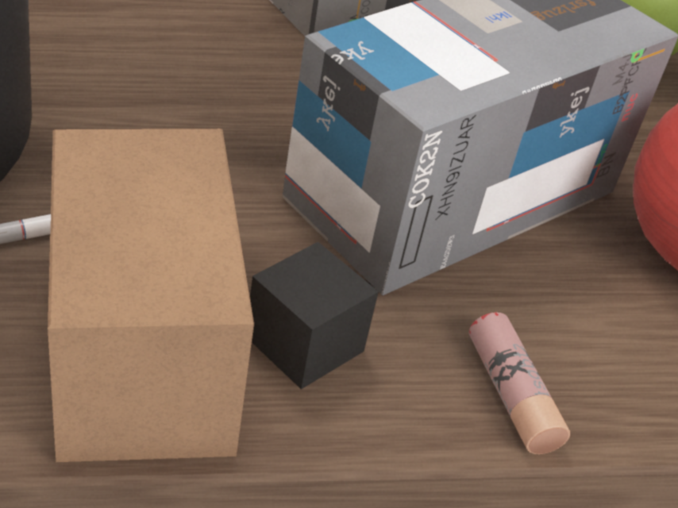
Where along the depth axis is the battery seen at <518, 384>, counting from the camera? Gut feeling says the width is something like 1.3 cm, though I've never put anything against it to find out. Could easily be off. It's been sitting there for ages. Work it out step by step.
Real size ~ 1.4 cm
Opposite edges: (498, 393), (537, 373)
Apparent size = sqrt((537 - 498)**2 + (393 - 373)**2) = 44 px
Focal length ~ 1070 px
Distance from the camera = focal length * real size / apparent size = 1070 * 1.4 / 44 = 34.0 cm
